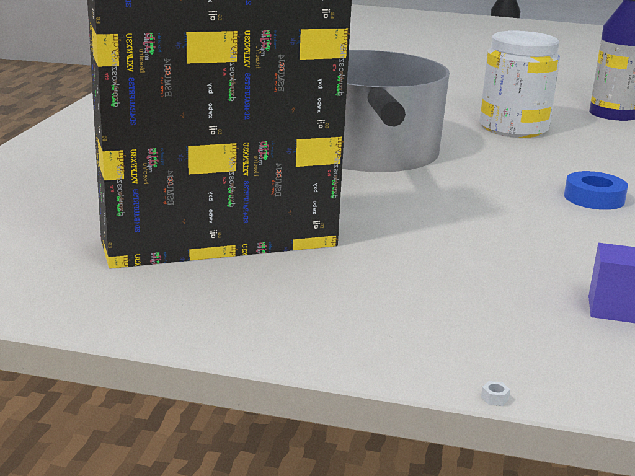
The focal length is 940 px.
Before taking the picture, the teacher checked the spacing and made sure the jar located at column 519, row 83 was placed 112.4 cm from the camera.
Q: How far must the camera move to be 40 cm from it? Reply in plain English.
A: It works out to 72.4 cm.
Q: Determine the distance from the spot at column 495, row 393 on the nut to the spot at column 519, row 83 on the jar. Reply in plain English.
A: Straight-line distance, the spot at column 495, row 393 on the nut to the spot at column 519, row 83 on the jar: 59.3 cm.
